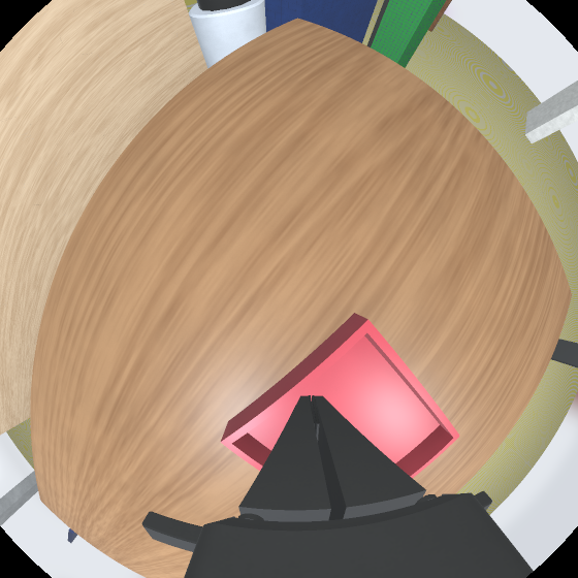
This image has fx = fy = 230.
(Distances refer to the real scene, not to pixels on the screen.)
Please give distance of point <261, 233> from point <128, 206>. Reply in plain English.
~106 mm
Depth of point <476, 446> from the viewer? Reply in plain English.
Around 153 mm.
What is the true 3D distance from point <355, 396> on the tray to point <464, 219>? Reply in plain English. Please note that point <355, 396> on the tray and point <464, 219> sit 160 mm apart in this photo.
I get 160 mm.
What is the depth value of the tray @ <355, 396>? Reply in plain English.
142 mm.
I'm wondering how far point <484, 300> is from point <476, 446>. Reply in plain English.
168 mm
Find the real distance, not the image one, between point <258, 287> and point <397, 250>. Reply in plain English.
Straight line: 94 mm.
